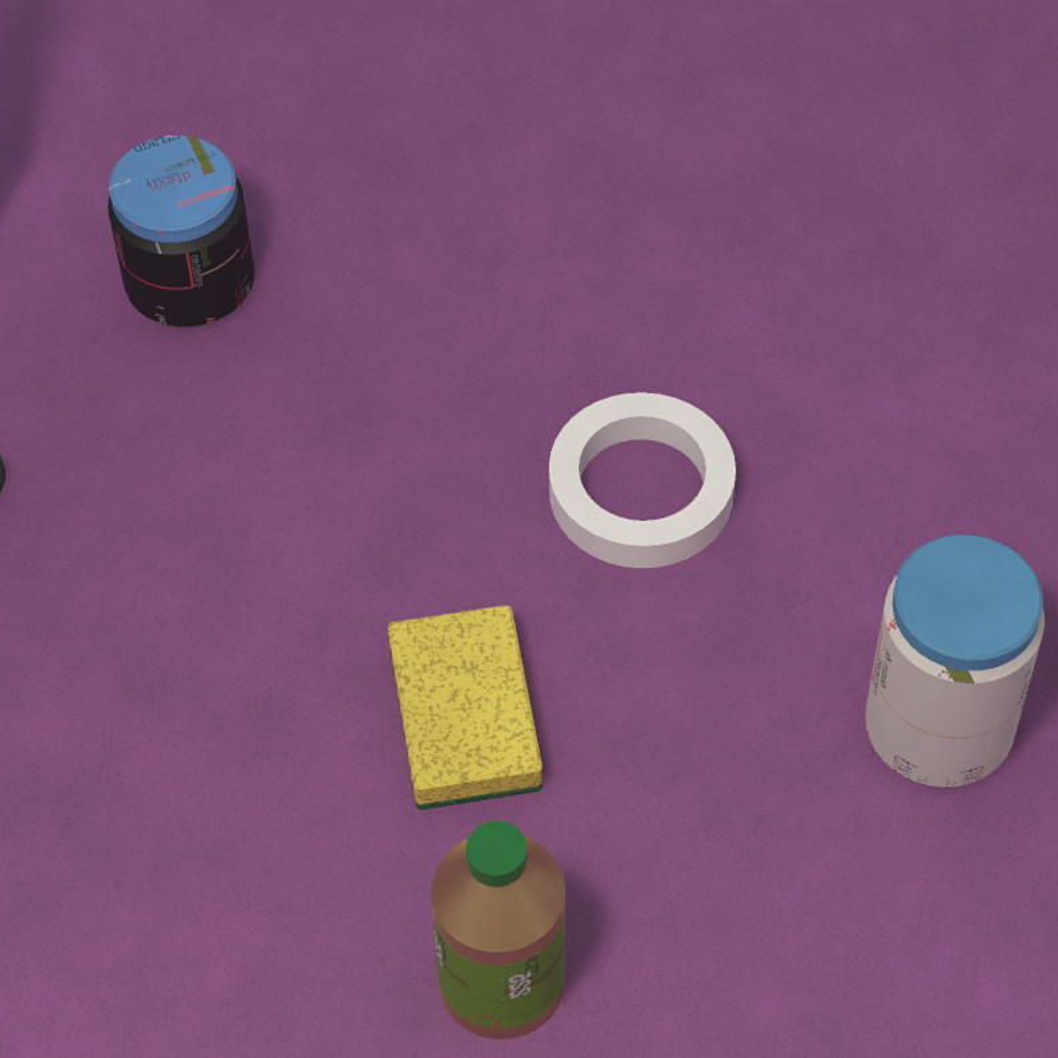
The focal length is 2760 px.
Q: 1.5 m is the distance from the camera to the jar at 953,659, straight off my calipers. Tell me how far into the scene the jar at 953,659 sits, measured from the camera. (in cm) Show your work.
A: Depth ≈ 150.0 cm (as stated)
No estimate is needed, so the answer is 150.0 cm.
